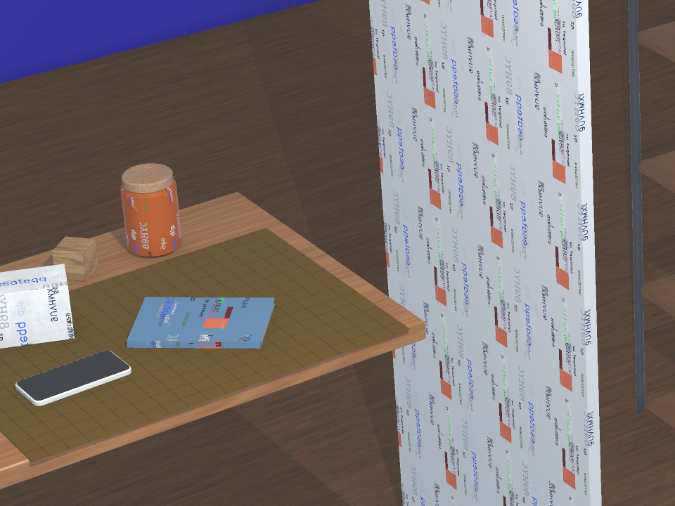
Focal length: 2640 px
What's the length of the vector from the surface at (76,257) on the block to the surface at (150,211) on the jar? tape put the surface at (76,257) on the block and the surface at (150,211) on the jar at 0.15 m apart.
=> 0.15 m
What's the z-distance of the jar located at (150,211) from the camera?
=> 4.51 m
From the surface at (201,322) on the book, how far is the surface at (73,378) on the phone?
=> 0.25 m
